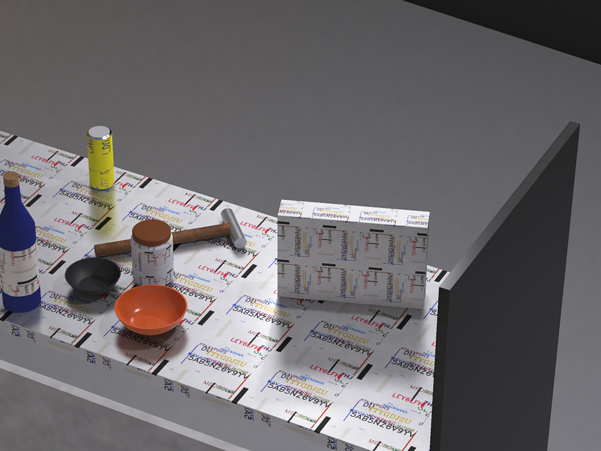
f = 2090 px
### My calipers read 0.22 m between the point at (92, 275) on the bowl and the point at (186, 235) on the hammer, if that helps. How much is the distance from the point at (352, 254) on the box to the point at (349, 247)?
I get 0.02 m.

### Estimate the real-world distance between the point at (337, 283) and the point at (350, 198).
1.99 m

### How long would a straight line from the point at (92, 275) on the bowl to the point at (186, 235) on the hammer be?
It comes to 0.22 m.

